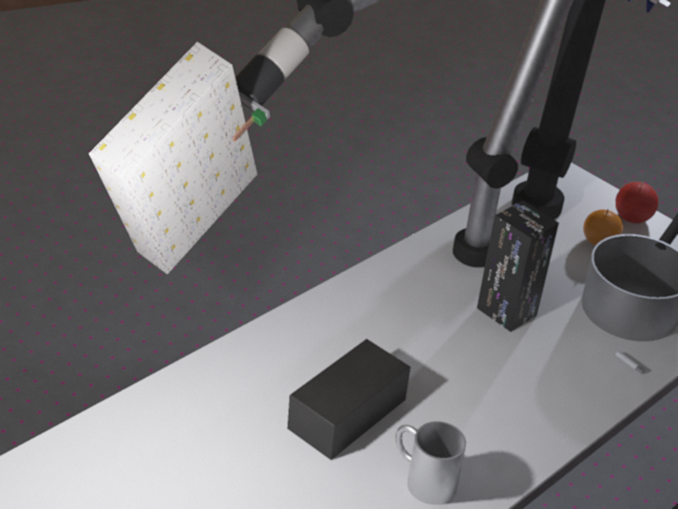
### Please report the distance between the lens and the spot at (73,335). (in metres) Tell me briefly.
I'd estimate 3 m.

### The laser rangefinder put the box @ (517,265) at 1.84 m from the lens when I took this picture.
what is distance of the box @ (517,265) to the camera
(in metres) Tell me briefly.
The depth is 1.84 m.

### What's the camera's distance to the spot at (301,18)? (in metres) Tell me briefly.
It's 1.69 m away.

